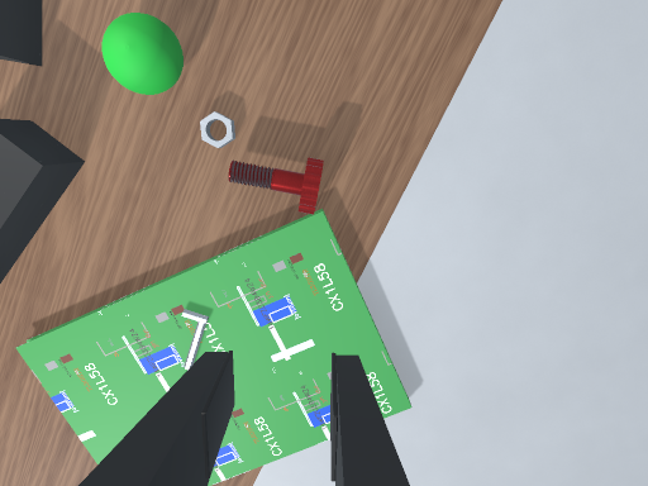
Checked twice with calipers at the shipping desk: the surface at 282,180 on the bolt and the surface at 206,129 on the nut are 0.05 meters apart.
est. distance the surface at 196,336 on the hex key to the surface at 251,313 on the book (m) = 0.034
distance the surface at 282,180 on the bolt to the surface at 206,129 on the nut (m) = 0.05
